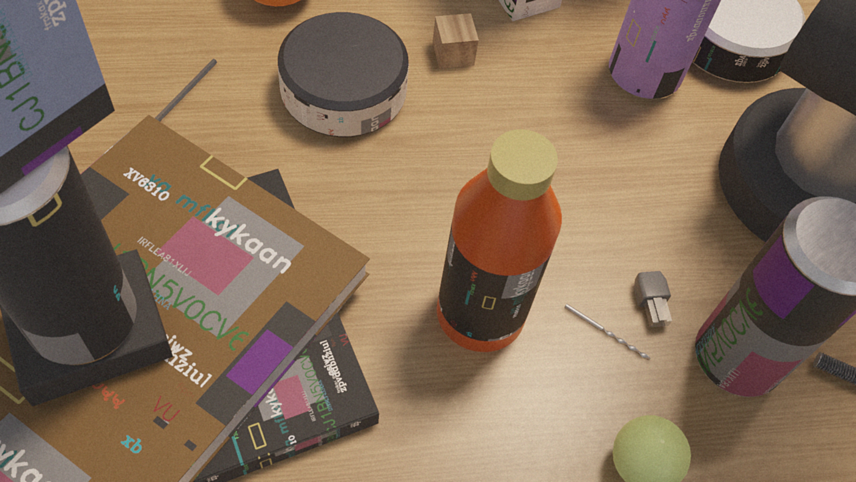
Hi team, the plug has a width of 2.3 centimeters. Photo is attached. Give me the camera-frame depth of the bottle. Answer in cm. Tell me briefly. 49 cm from the camera.
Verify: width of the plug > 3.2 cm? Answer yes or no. no
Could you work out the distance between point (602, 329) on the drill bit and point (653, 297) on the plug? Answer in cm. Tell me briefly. It comes to 4.2 cm.
